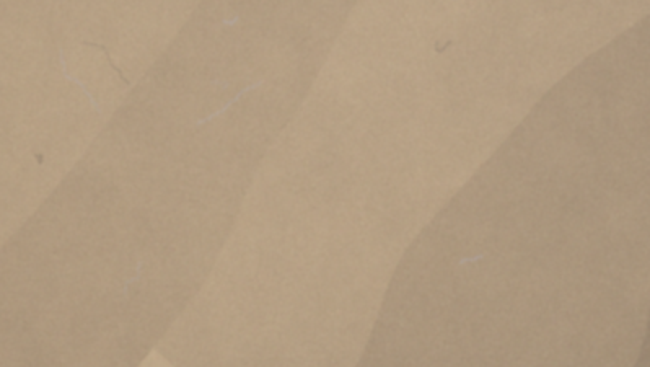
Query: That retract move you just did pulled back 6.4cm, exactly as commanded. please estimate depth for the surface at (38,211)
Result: Estimated at 22.8cm.
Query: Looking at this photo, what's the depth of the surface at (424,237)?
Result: I'd estimate 21.2cm.
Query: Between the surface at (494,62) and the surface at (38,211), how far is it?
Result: About 13cm.
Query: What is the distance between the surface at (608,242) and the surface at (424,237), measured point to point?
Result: It comes to 4.8cm.
